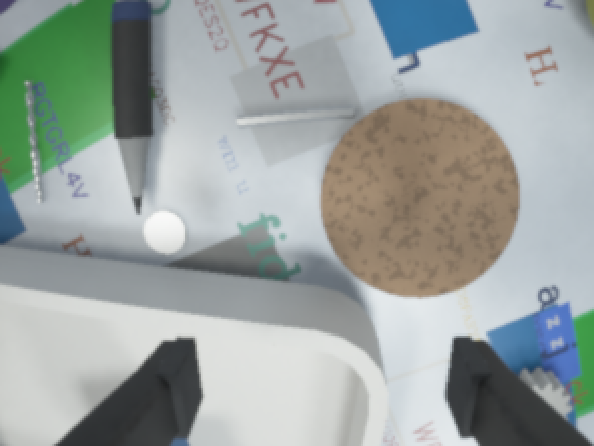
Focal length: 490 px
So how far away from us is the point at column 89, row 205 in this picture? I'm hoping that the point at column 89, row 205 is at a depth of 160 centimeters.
21.8 centimeters
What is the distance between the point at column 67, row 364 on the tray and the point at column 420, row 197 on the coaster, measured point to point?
20.1 centimeters
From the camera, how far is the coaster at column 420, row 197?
20.2 centimeters
